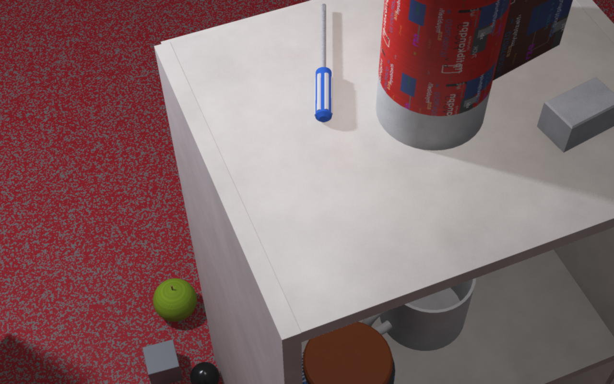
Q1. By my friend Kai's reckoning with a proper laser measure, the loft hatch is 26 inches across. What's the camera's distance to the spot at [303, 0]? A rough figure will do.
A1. 67 inches

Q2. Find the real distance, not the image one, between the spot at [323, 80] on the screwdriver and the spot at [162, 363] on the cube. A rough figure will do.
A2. 24 inches

